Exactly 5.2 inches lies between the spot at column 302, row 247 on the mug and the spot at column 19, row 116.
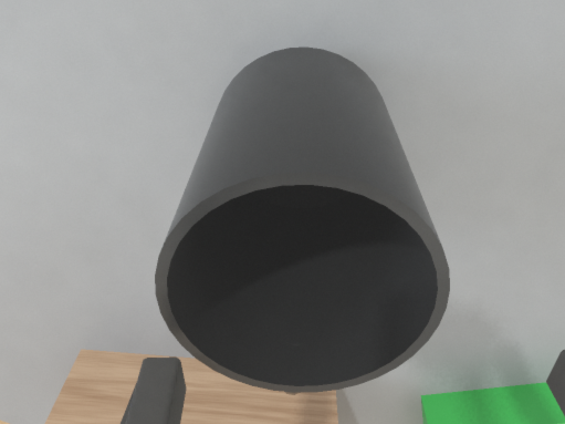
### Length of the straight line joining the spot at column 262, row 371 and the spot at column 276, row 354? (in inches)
0.3 inches

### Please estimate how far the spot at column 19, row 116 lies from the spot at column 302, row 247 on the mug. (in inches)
5.2 inches

